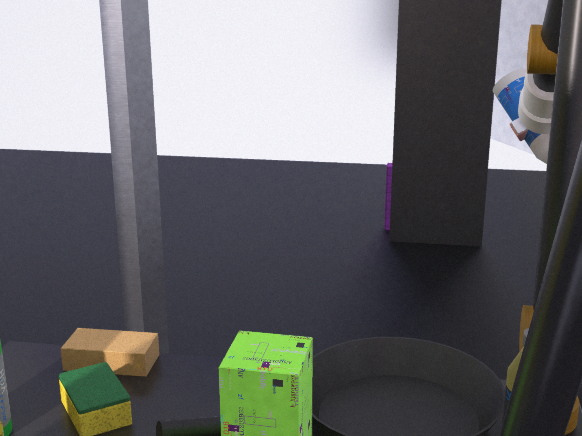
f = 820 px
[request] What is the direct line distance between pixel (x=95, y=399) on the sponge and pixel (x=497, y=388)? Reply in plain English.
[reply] In the real scene, pixel (x=95, y=399) on the sponge and pixel (x=497, y=388) are separated by 18.2 inches, point to point.
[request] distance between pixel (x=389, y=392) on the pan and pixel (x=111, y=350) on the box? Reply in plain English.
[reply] As the crow flies, pixel (x=389, y=392) on the pan to pixel (x=111, y=350) on the box is 14 inches.
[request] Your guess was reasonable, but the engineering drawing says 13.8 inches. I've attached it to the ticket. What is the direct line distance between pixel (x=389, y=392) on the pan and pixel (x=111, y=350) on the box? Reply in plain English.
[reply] Taking depth into account, pixel (x=389, y=392) on the pan and pixel (x=111, y=350) on the box are 13.8 inches apart.
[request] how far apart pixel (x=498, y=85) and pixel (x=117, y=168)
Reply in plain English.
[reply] The distance from pixel (x=498, y=85) to pixel (x=117, y=168) is 41.9 inches.
